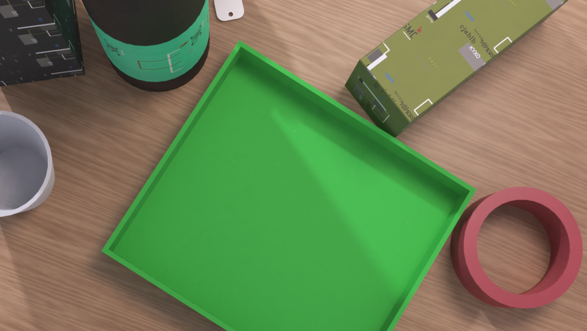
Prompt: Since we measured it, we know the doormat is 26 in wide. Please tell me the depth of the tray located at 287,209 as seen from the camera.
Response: ~33.1 in.

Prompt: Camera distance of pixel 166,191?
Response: ~32.9 in.

